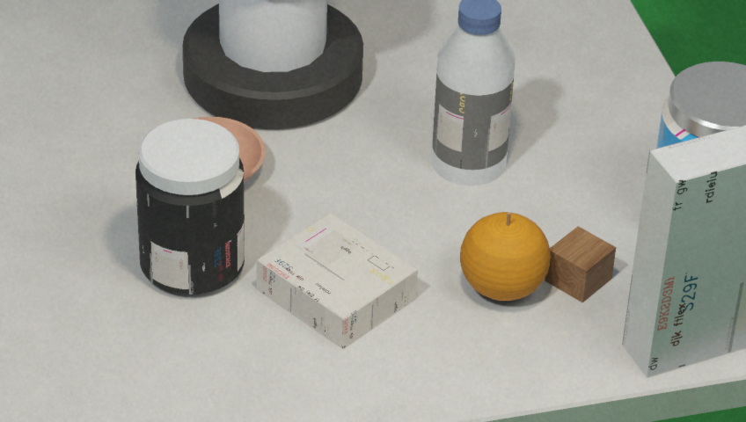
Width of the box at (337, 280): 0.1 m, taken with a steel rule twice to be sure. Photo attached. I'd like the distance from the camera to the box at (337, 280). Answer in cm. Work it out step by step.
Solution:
True size ≈ 10.0 cm (your figure)
Edges: (284, 243), (390, 316)
Size in the image = sqrt((390 - 284)^2 + (316 - 243)^2) = 129 px
Focal length ≈ 2220 px
Distance from the camera = focal length * true size / size in the image = 2220 * 10.0 / 129 = 172.1 cm
